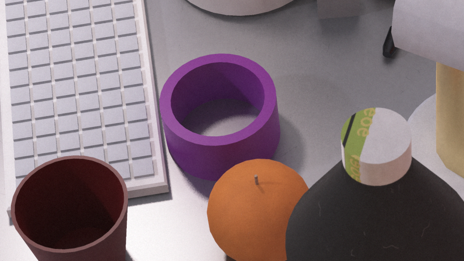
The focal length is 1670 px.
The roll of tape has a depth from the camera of 1.38 m.
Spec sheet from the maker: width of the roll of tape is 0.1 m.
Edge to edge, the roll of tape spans 0.1 m.
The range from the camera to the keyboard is 1.52 m.
